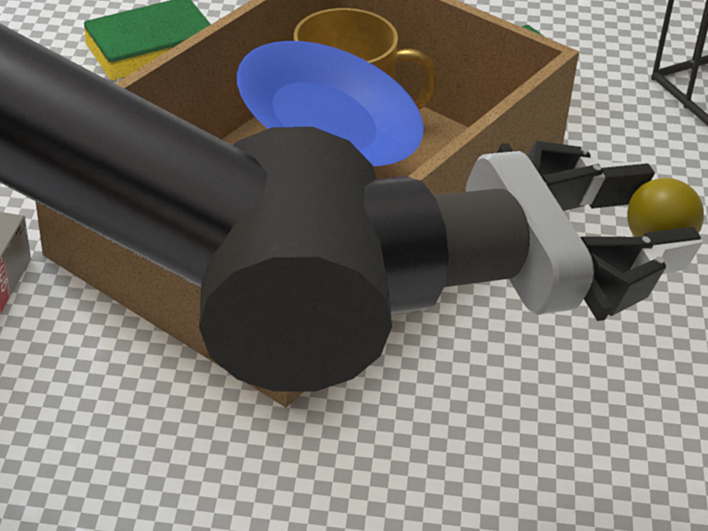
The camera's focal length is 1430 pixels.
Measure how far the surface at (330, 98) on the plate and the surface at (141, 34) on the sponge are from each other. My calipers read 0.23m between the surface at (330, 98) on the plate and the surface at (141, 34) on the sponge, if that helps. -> 0.23m
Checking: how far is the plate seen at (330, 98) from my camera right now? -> ~1m
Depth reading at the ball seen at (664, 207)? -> ~0.69m
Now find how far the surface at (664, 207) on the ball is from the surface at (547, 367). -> ~0.26m
